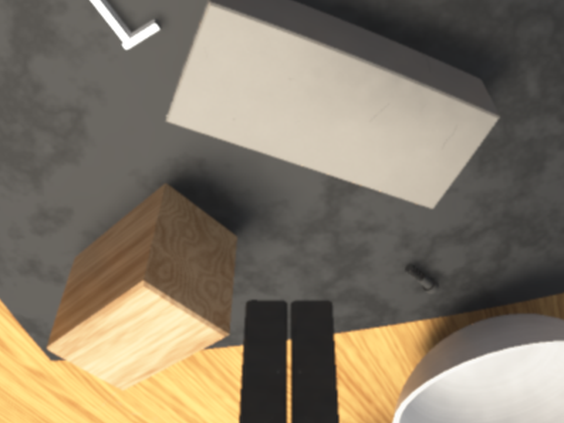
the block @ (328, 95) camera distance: 19 centimetres
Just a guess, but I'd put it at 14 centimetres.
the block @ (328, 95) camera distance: 19 centimetres
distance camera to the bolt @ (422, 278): 29 centimetres
